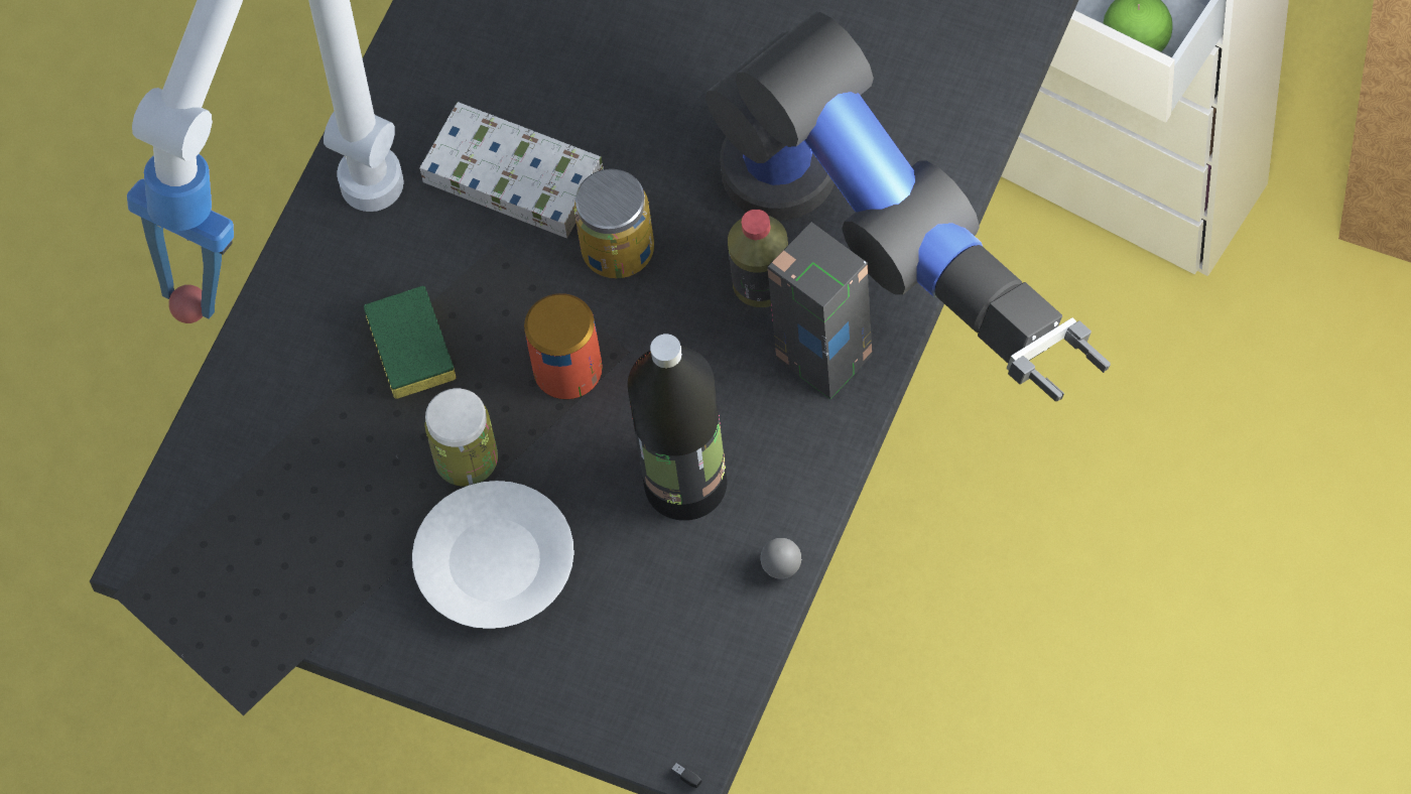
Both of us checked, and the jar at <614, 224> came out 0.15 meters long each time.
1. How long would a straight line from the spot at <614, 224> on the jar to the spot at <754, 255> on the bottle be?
0.19 meters
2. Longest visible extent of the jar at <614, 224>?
From what you told me, 0.15 meters.
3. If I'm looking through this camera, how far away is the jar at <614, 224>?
It's 5.52 meters away.
